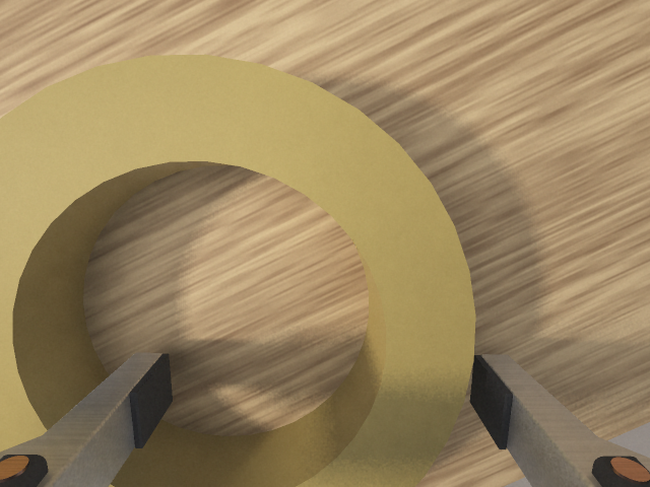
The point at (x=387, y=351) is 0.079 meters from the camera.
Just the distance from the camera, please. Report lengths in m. 0.079 meters
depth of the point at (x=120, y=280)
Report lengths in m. 0.099 meters
